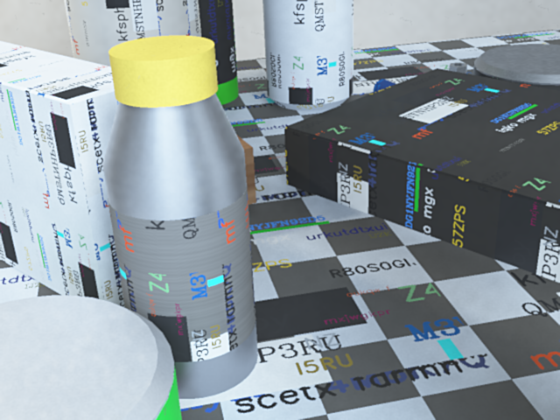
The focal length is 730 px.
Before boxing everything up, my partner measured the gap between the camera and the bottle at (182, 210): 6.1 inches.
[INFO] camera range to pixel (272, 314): 8.2 inches.
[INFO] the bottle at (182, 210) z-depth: 6.1 inches.
